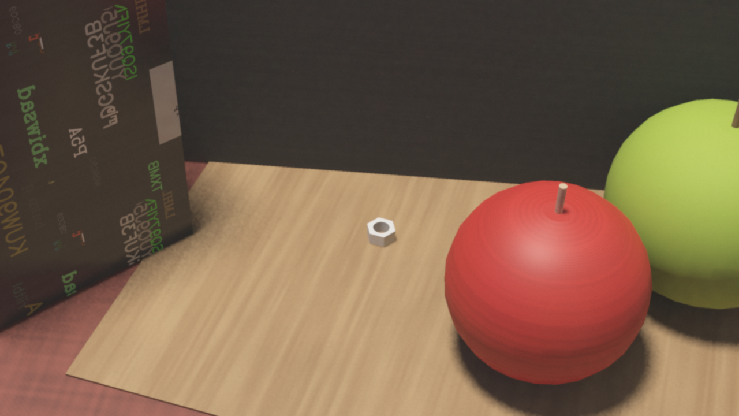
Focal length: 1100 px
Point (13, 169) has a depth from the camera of 344 mm.
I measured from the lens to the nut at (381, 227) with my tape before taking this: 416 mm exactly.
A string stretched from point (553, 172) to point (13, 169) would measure 205 mm.
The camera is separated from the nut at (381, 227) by 416 mm.
